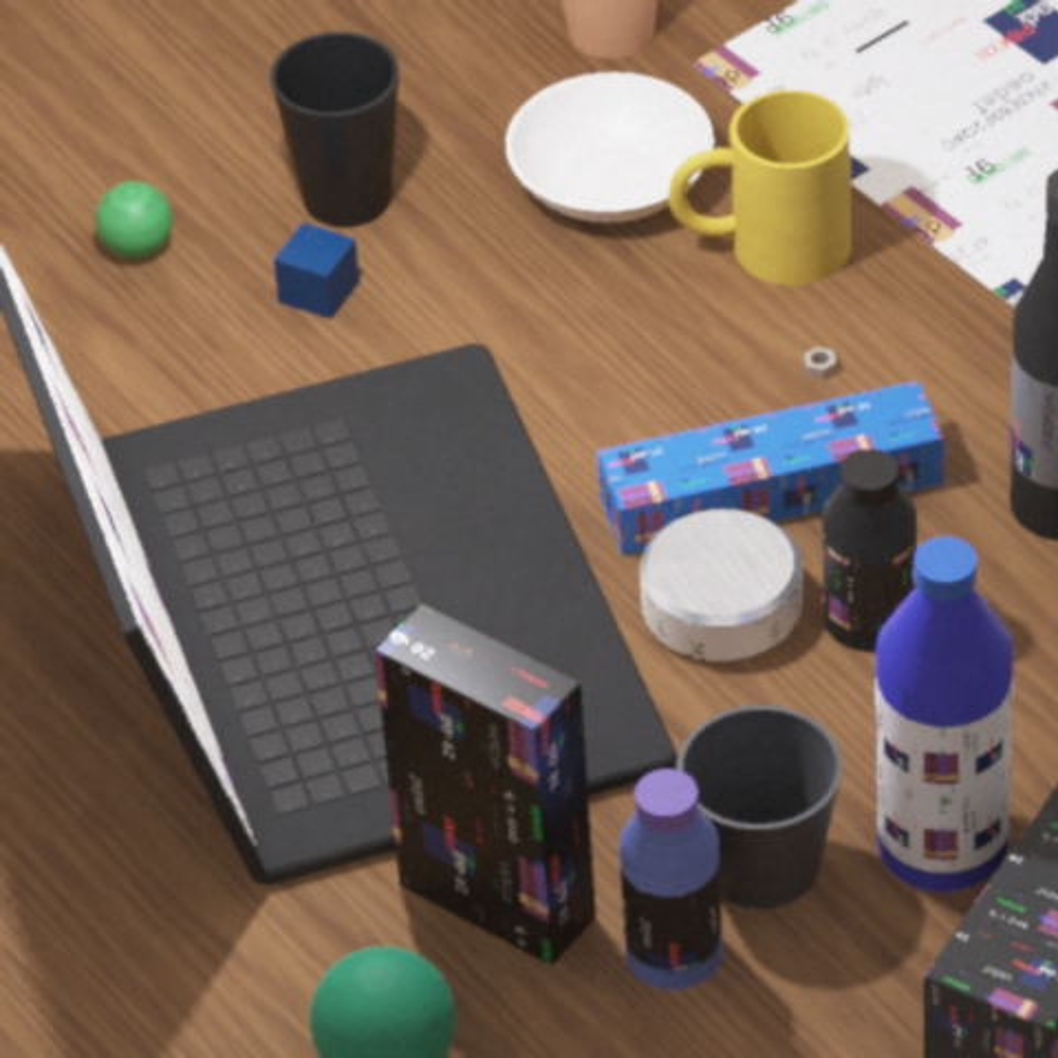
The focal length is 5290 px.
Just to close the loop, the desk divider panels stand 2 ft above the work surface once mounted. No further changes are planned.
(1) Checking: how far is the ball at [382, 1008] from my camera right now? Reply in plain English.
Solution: Seen from the camera, the ball at [382, 1008] lies at a depth of 8 ft.
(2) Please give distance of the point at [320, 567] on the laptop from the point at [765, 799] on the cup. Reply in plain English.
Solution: The 3D distance between the point at [320, 567] on the laptop and the point at [765, 799] on the cup comes to 1 ft.
